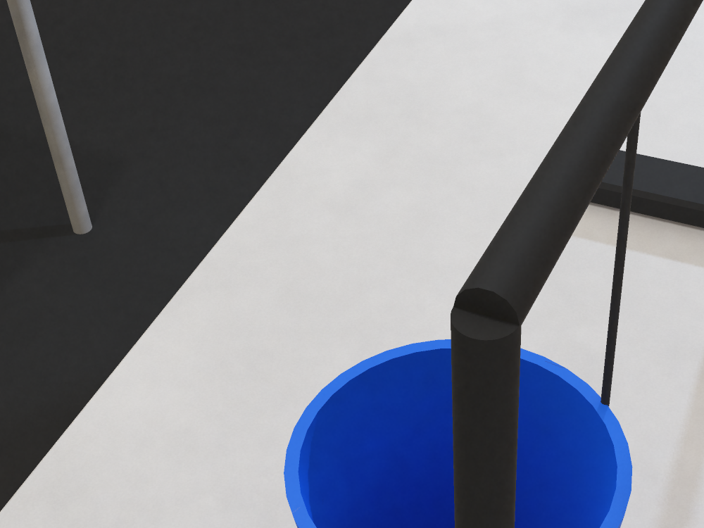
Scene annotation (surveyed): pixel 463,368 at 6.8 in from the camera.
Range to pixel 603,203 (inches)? 22.9 in.
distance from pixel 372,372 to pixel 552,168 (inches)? 5.1 in.
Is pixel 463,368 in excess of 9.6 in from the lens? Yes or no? No.
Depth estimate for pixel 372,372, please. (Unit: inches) 12.1 in.
